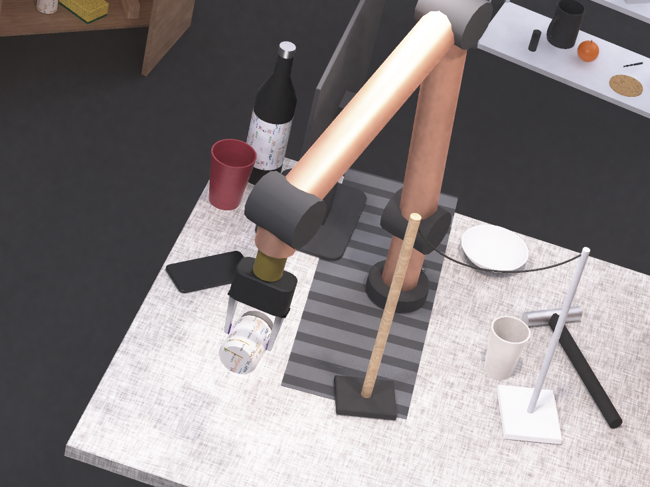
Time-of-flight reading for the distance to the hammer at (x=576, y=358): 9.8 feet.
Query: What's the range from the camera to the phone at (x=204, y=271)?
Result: The depth is 9.8 feet.
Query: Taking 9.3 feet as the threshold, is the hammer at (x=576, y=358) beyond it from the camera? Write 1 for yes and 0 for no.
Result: 1
